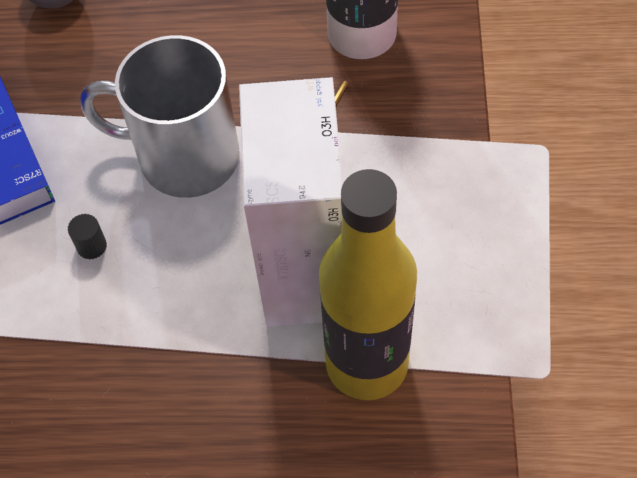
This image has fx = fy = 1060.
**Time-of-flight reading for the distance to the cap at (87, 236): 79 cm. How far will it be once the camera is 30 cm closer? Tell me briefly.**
Going by the figure you gave, it's 49 cm.

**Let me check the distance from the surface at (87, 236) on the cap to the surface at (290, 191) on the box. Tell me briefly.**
Straight line: 22.2 cm.

